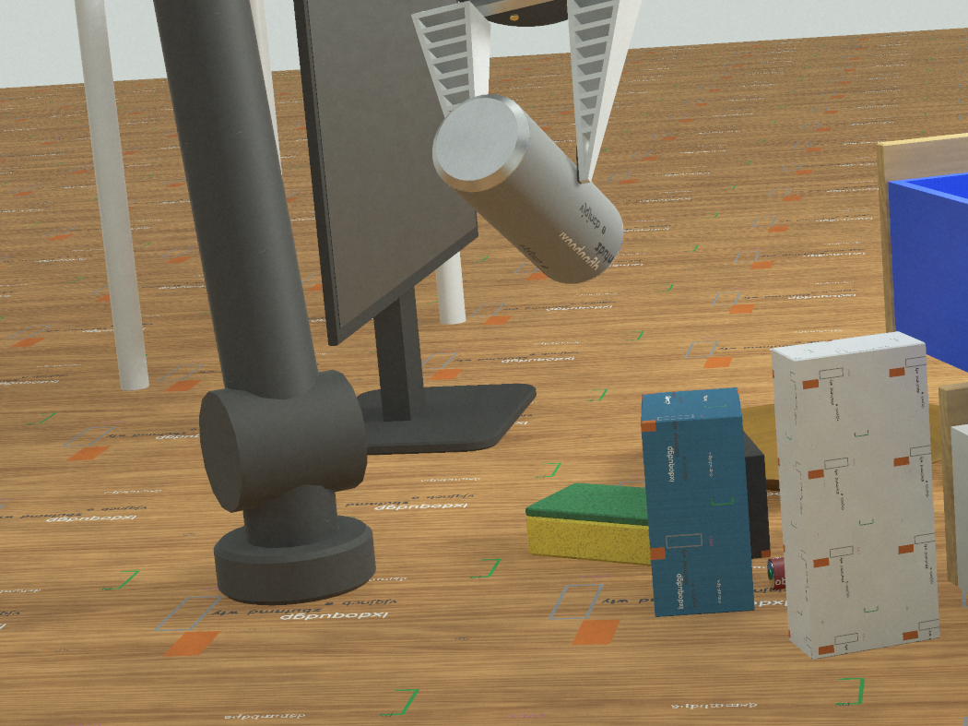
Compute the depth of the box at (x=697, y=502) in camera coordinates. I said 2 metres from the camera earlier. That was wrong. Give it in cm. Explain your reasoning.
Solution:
Real span ≈ 14.7 cm
Edge pixels: (689, 390), (704, 614)
Span in the image = √((704 − 689)² + (614 − 390)²) = 225 px
Focal length ≈ 2390 px
Distance from the camera = focal length × real span / span in the image = 2390 × 14.7 / 225 = 156.1 cm
